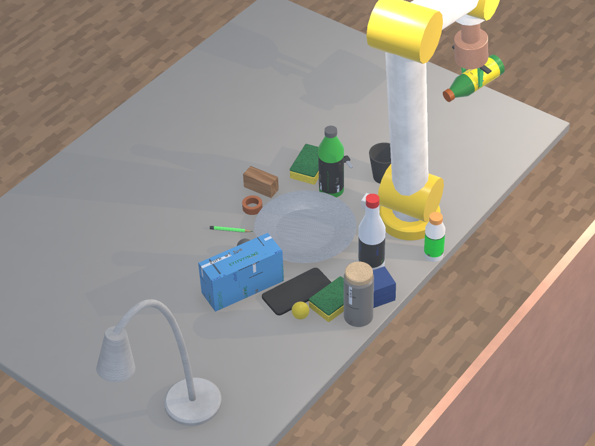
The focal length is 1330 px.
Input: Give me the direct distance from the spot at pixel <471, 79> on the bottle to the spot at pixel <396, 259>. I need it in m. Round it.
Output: 0.5 m
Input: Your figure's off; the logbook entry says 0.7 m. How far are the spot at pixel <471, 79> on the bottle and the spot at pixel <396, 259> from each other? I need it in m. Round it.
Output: 0.7 m
